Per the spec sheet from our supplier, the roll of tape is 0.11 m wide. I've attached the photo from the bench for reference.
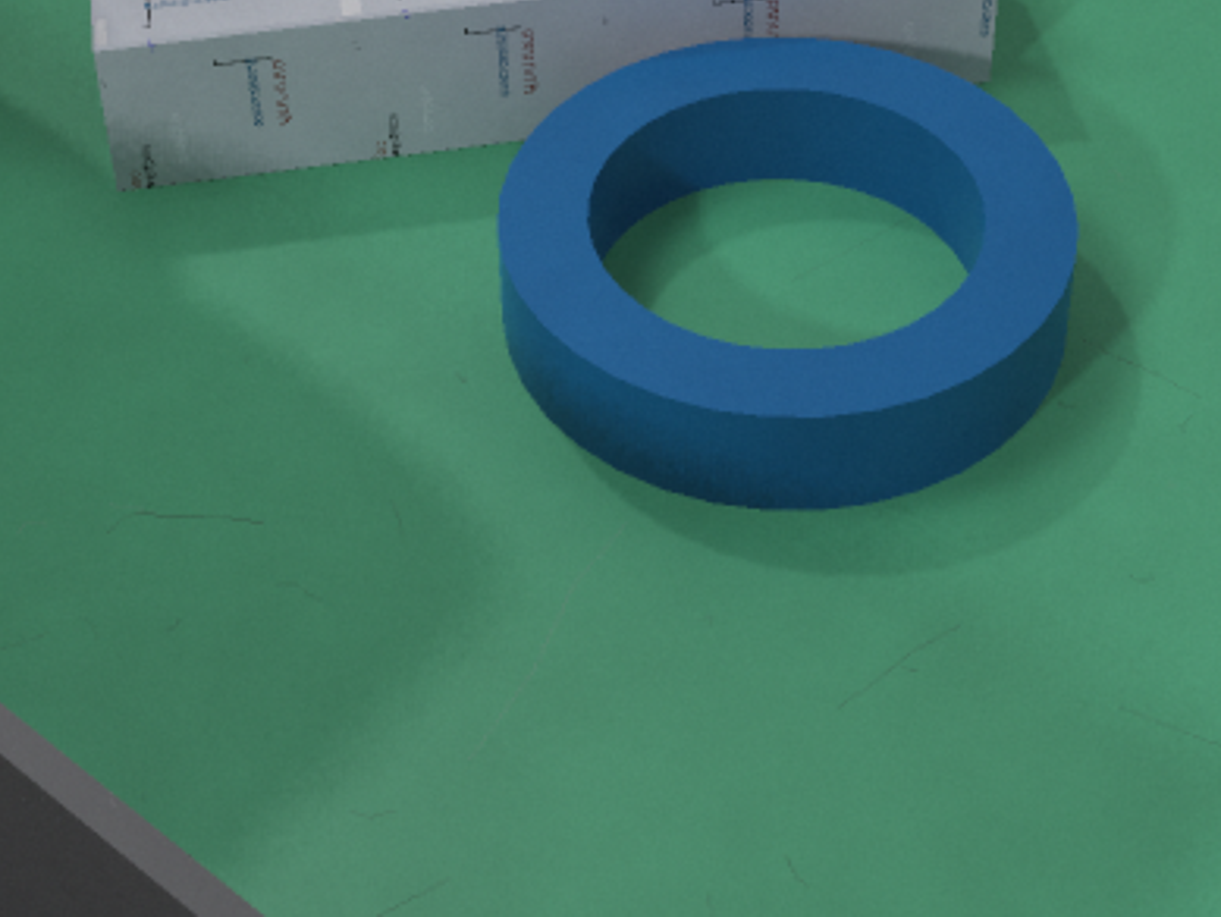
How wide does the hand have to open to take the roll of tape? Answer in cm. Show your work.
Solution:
Real size ≈ 11.0 cm (given)
Answer: 11.0 cm
